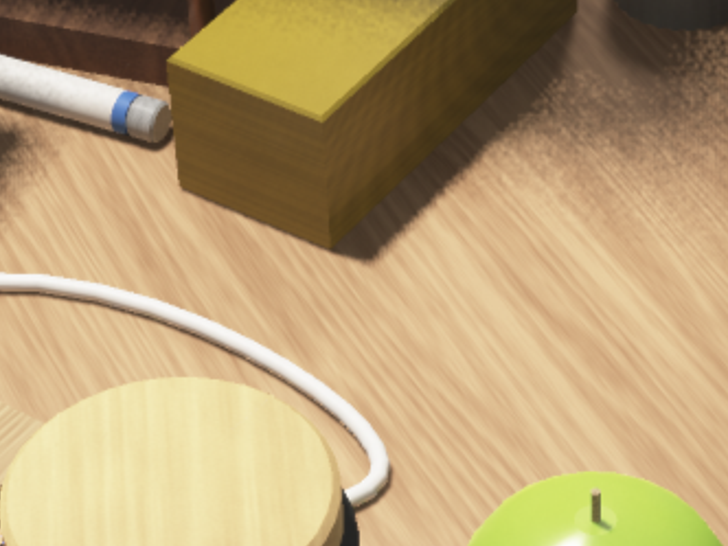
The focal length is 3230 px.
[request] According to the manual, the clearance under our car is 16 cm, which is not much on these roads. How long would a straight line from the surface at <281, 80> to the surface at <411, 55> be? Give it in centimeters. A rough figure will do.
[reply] 4
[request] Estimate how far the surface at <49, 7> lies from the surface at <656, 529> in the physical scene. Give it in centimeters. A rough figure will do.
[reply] 36
